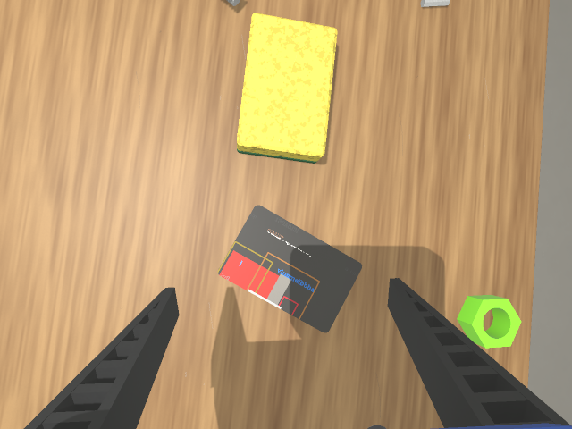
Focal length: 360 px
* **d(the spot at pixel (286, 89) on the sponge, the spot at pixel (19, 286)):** 21 centimetres.
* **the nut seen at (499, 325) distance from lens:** 25 centimetres.
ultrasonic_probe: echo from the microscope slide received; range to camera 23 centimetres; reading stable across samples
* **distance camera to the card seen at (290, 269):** 24 centimetres.
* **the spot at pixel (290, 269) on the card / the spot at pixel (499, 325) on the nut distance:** 15 centimetres.
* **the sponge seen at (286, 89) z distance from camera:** 23 centimetres.
